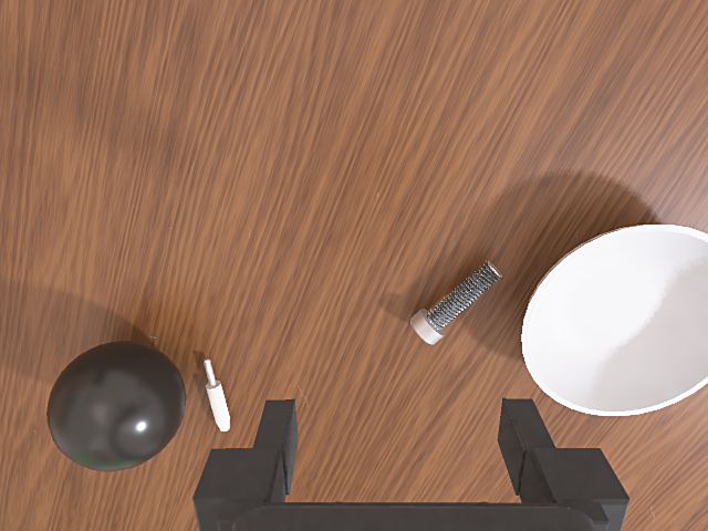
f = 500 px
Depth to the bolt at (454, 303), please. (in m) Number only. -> 0.256
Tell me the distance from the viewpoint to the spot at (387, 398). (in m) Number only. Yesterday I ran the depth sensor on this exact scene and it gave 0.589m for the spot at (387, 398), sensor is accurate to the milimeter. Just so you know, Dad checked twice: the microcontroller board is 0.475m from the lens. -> 0.589
